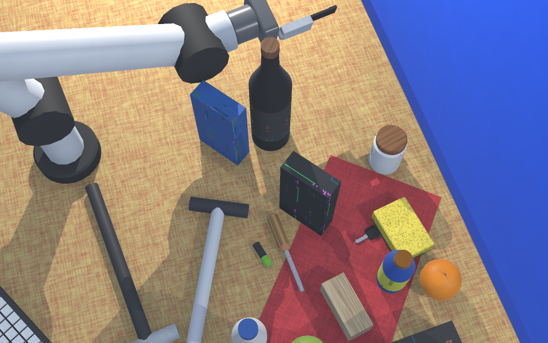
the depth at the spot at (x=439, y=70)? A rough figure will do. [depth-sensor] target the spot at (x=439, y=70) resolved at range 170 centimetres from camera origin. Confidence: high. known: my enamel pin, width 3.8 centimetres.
170 centimetres.

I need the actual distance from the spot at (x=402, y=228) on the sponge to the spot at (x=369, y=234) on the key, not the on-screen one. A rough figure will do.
7 centimetres.

